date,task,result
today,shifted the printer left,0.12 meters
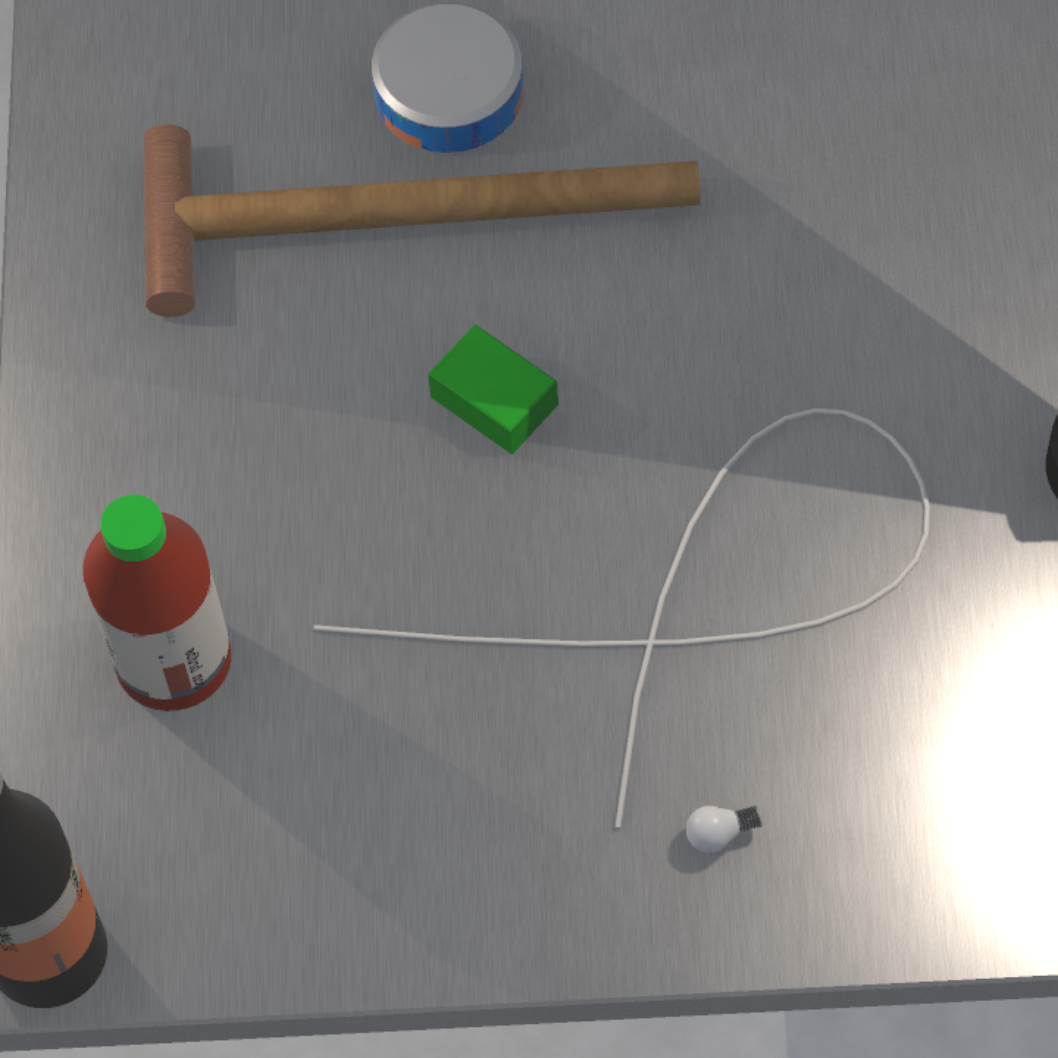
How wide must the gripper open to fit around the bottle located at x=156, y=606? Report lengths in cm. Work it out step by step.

Depth ≈ 164.9 cm
Edge pixels: (97, 621), (214, 582)
Apparent size = √((214 - 97)² + (621 - 582)²) = 123 px
Focal length ≈ 3330 px
Physical size = depth · apparent size / focal length = 164.9 · 123 / 3330 = 6.1 cm
